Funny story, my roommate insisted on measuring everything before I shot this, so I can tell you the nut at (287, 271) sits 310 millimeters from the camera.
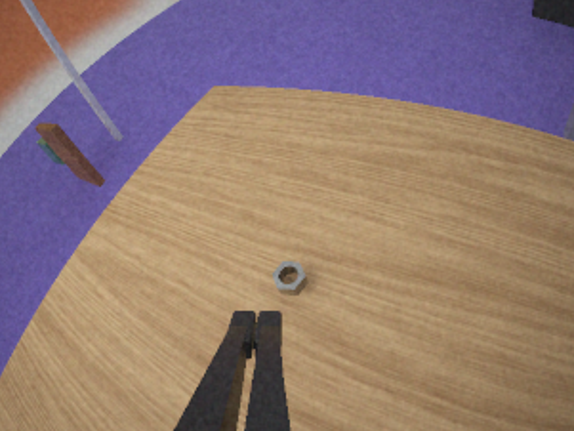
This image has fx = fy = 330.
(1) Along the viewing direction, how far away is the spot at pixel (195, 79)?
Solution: around 2464 millimeters
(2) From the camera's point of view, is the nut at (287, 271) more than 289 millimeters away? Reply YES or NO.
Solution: YES
